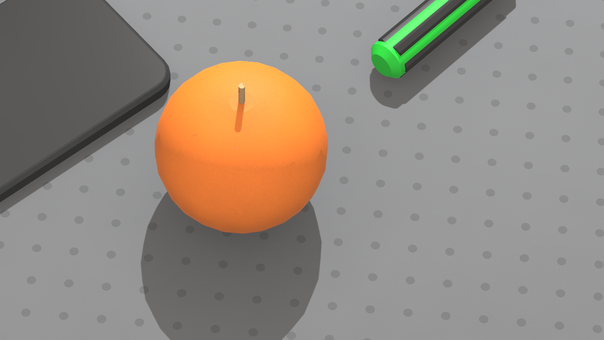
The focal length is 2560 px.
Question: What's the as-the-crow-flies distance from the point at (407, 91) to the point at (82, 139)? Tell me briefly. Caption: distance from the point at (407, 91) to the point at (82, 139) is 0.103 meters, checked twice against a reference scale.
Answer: Using the given value, 0.103 meters.

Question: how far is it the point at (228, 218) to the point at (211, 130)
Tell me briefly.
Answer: I get 0.027 meters.

